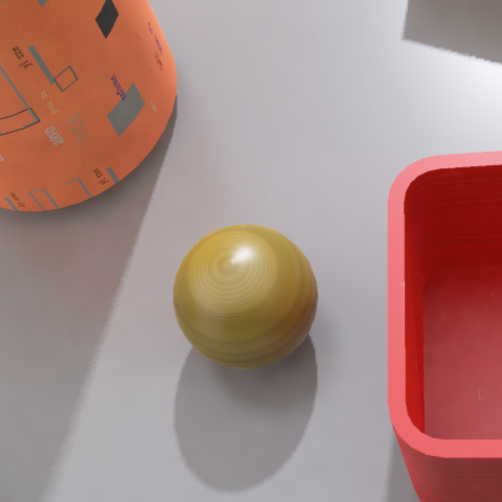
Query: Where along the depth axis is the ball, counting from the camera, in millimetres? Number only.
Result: 278
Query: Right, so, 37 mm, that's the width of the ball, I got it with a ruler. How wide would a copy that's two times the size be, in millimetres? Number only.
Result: 74
